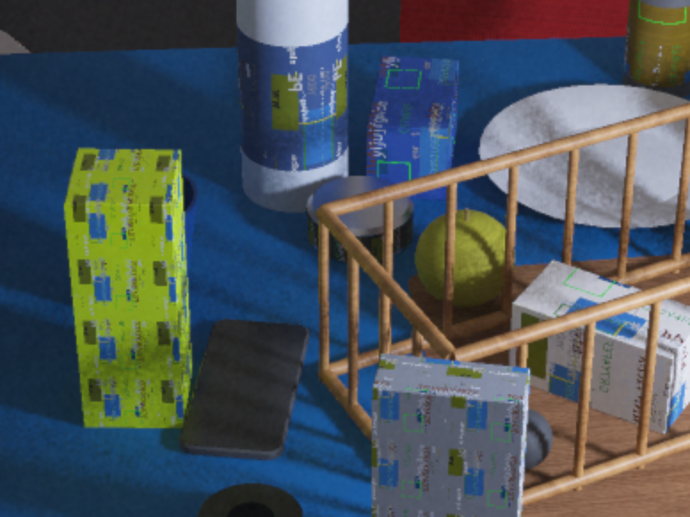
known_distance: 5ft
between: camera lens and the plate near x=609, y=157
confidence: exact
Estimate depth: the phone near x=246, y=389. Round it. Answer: 4ft
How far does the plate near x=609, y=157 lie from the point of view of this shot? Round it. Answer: 5ft
